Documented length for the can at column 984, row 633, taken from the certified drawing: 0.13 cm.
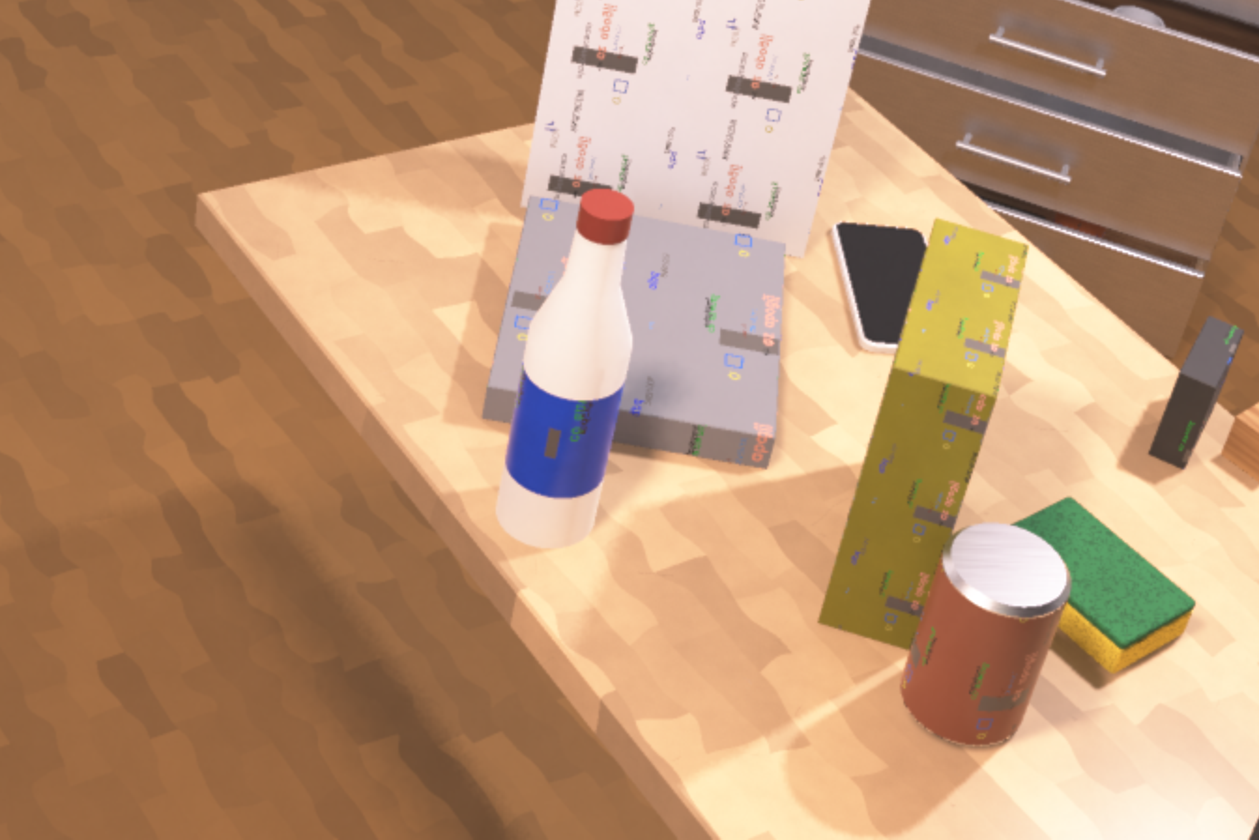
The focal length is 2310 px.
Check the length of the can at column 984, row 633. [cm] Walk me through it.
0.13 cm can't be right, so I'll go by the picture.
Distance ≈ 130.1 cm
Opposite edges: (950, 739), (1020, 528)
Span in pixels = √((1020 − 950)² + (739 − 528)²) = 222 px
Real span = distance × span in pixels ÷ focal length = 130.1 × 222 ÷ 2310 = 12.5 cm
